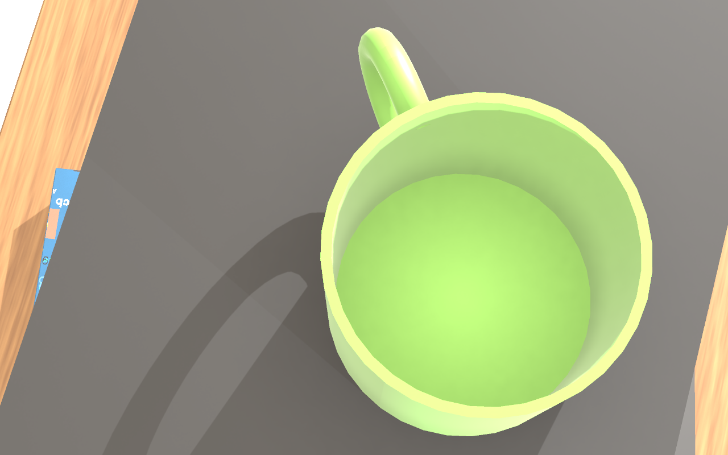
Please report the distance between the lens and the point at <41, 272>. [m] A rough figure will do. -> 1.05m from the camera.
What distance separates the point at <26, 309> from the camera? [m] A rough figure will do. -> Somewhere near 1.11m.
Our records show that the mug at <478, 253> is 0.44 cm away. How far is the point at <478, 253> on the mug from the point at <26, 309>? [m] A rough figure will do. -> The distance is about 0.75m.
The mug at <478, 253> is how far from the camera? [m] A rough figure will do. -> 0.44 cm can't be right. It looks like about 0.44m.
